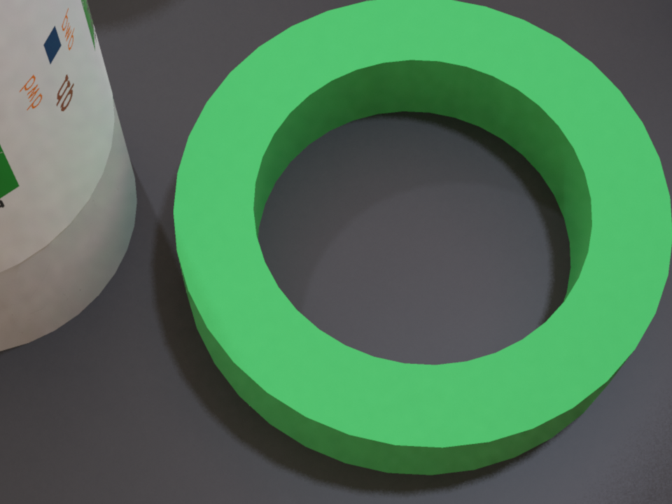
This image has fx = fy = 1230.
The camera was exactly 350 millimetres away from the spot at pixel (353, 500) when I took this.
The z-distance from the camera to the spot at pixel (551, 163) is 382 millimetres.
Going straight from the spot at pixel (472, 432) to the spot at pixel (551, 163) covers 98 millimetres.
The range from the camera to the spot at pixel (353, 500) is 350 millimetres.
